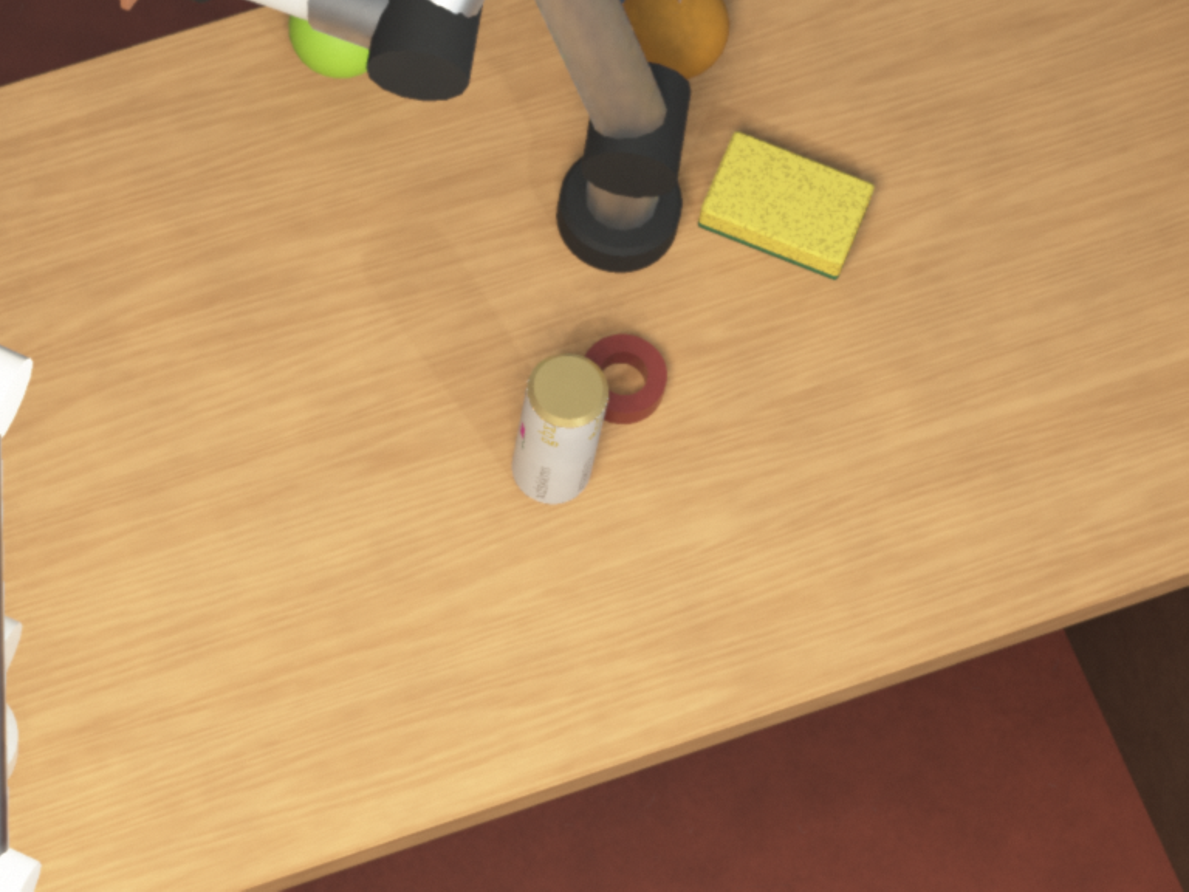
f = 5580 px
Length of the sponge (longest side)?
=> 0.1 m
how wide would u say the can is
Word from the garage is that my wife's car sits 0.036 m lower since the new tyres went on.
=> 0.05 m
